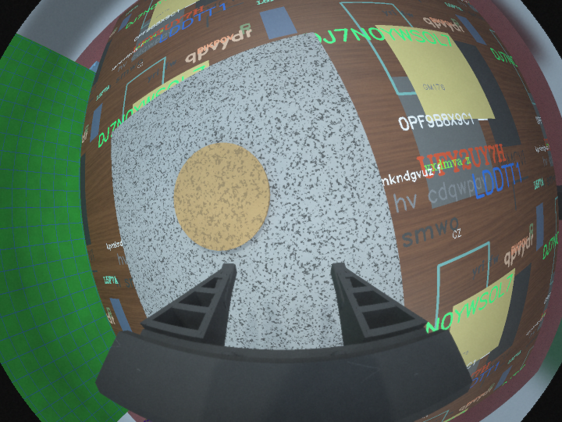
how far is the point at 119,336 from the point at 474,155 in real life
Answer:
approximately 27.5 centimetres
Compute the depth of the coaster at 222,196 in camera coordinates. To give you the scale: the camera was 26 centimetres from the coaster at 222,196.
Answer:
26 centimetres
